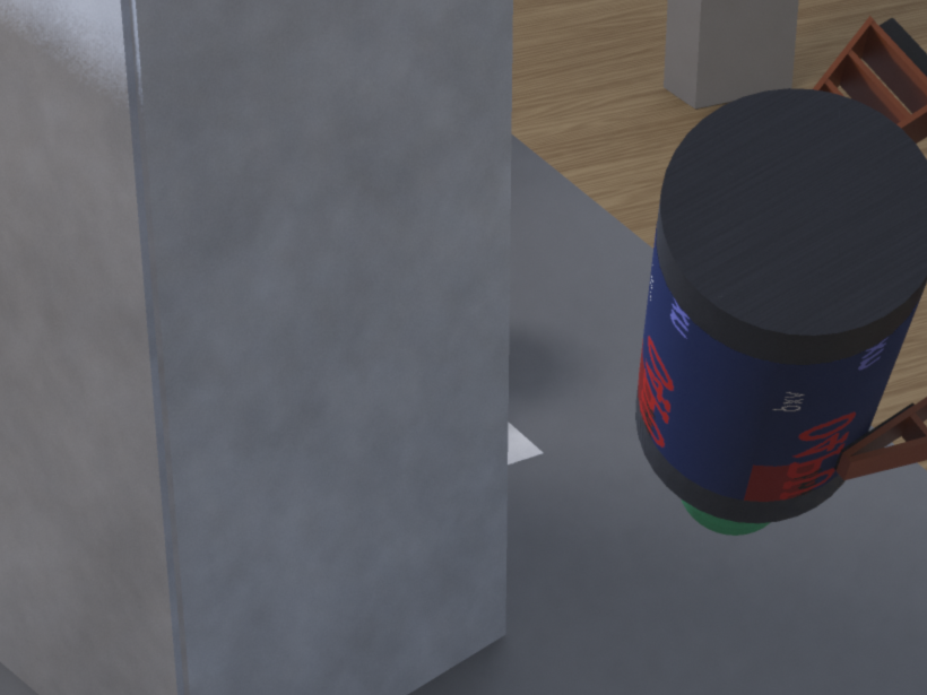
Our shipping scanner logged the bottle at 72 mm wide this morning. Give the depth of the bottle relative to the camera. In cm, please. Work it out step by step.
True size = 7.2 cm (given)
Edges: (652, 264), (895, 359)
Apparent size = √((895 − 652)² + (359 − 264)²) = 261 px
Focal length ≈ 2080 px
Distance from the camera = focal length × true size / apparent size = 2080 × 7.2 / 261 = 57.4 cm
